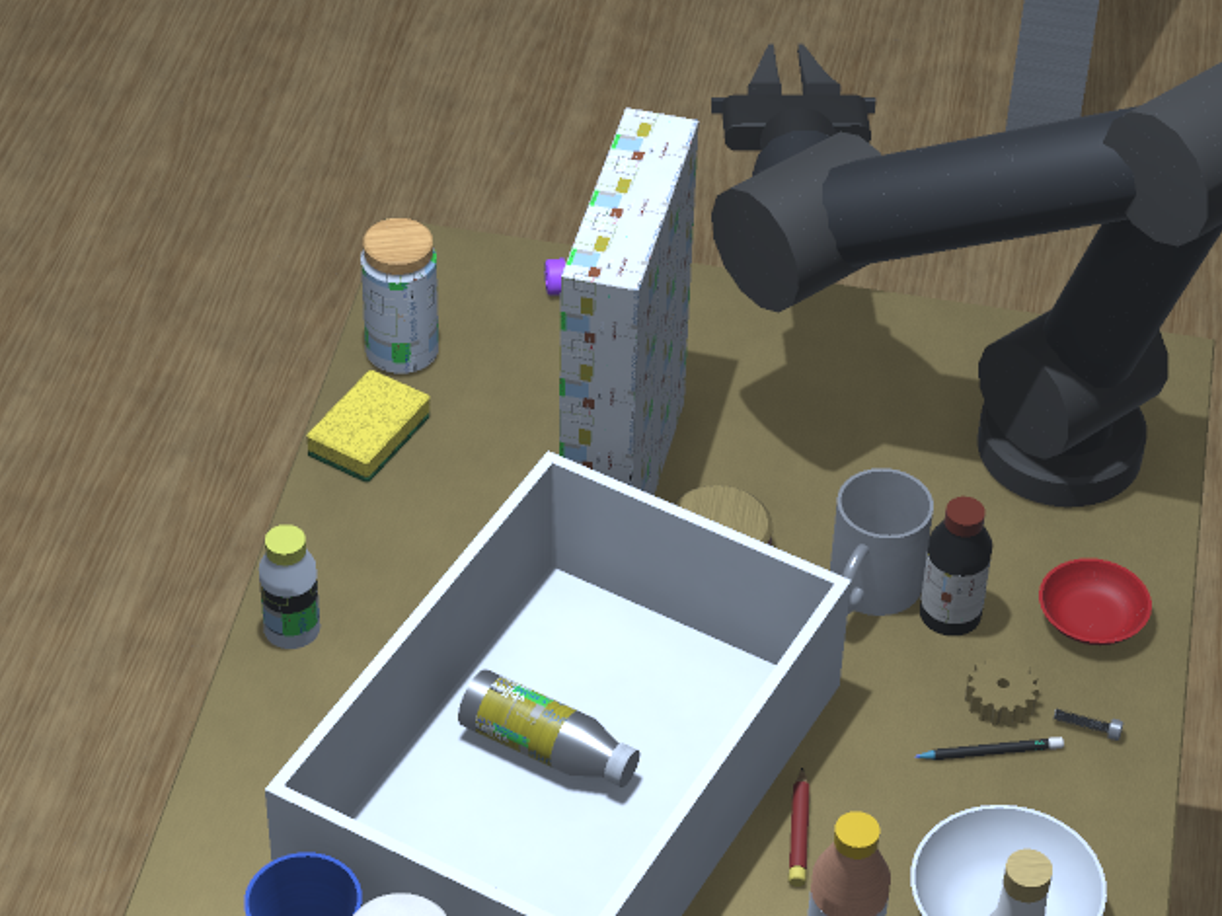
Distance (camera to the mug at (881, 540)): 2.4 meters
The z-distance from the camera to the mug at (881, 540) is 2.4 meters.
